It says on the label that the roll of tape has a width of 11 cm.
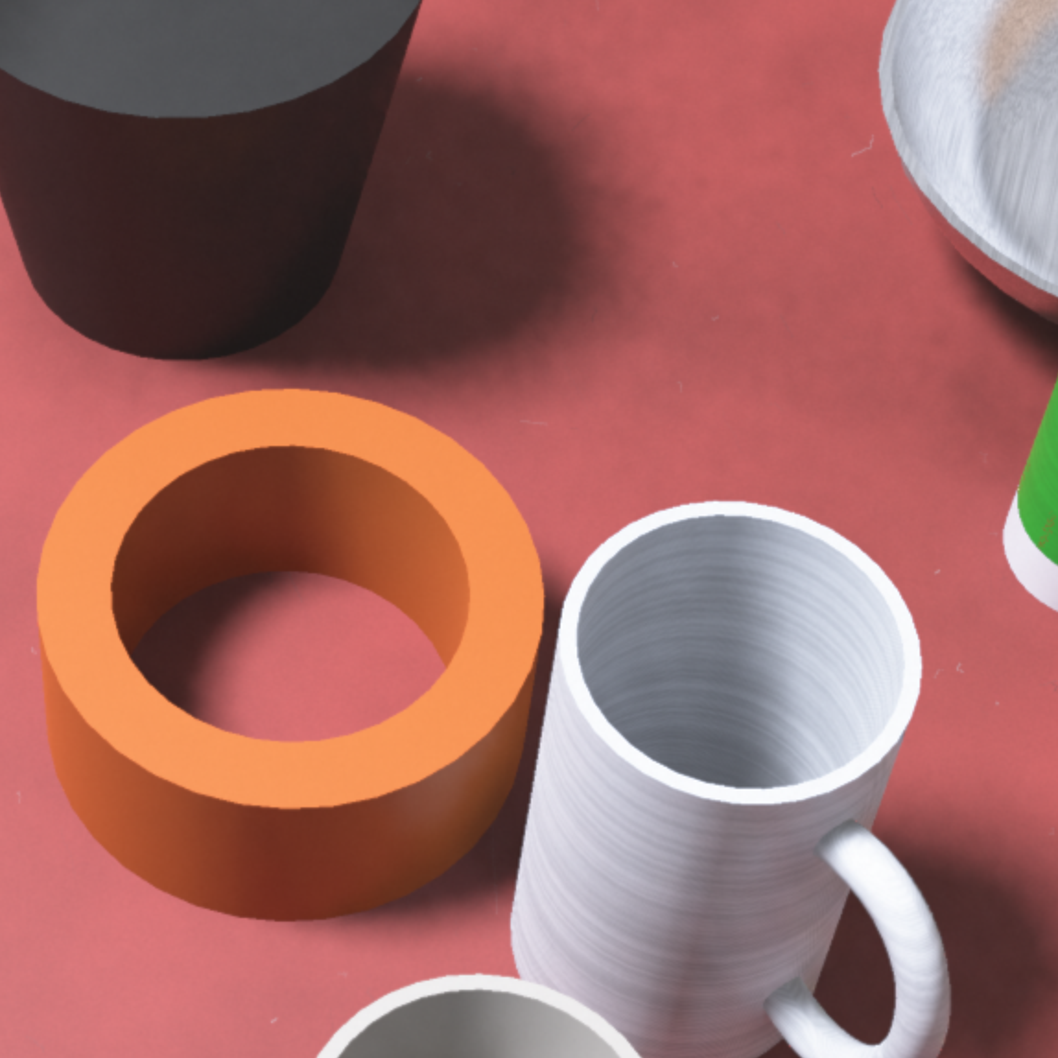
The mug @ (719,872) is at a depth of 60.5 cm.
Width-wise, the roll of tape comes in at 11 cm.
